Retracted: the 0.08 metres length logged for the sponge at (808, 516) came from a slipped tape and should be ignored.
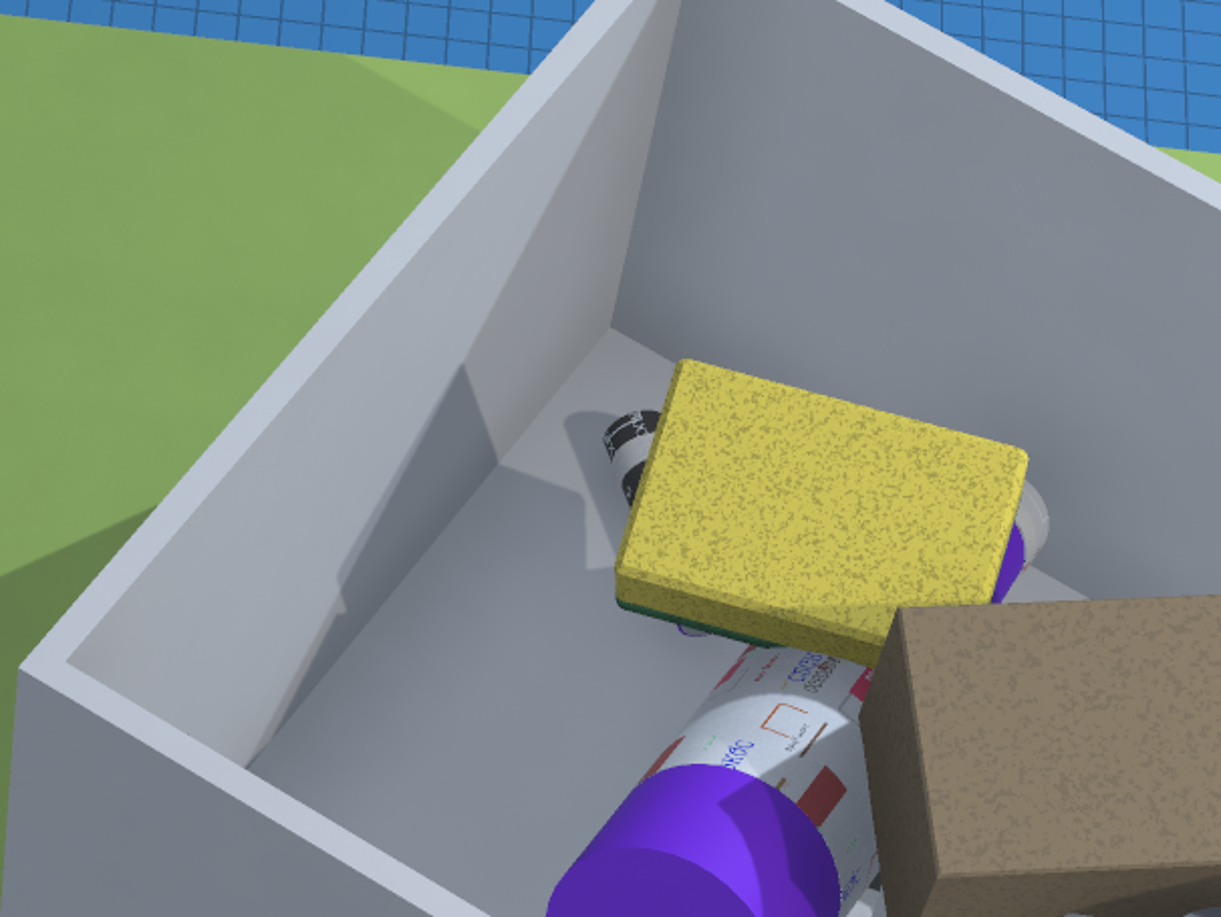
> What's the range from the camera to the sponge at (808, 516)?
1.28 metres
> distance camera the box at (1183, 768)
1.22 metres
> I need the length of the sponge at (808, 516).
0.09 metres
